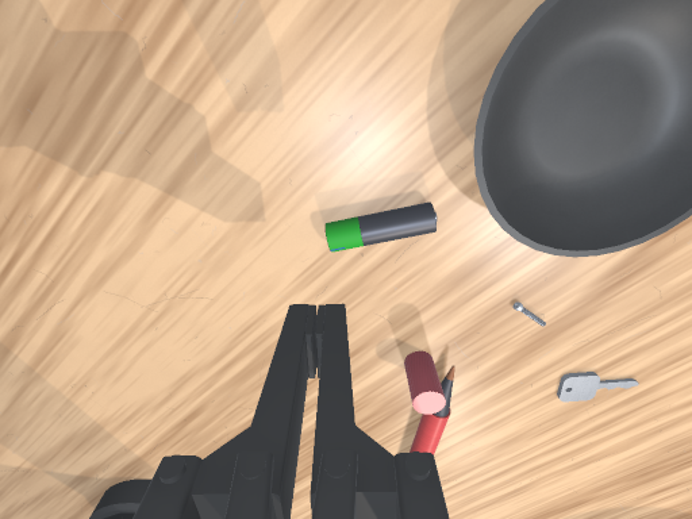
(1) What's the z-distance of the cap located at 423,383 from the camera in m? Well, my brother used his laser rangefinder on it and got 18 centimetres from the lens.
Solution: That's 0.18m.
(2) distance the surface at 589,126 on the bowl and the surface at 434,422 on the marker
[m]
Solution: It comes to 0.177m.
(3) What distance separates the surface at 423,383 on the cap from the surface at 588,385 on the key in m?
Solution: I get 0.114m.
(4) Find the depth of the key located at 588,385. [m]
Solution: The camera is 0.21m from the key located at 588,385.
